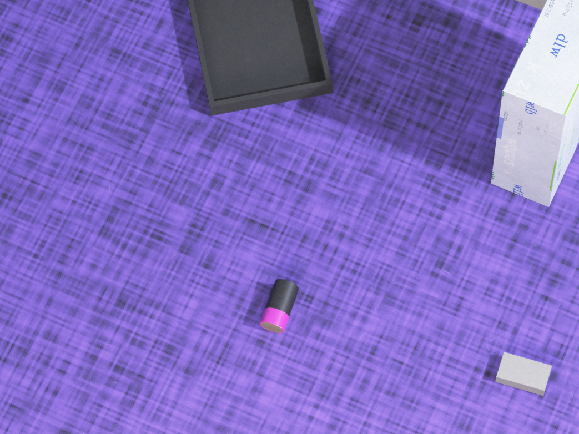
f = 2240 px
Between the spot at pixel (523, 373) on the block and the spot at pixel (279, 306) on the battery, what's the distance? Taking depth into account, the spot at pixel (523, 373) on the block and the spot at pixel (279, 306) on the battery are 0.8 feet apart.
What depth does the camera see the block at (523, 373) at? The block at (523, 373) has a depth from the camera of 7.4 feet.
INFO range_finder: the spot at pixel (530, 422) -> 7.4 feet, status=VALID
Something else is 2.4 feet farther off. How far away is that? That would be 9.8 feet.
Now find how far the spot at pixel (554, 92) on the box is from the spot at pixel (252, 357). Taking depth into account, the spot at pixel (554, 92) on the box and the spot at pixel (252, 357) are 1.4 feet apart.
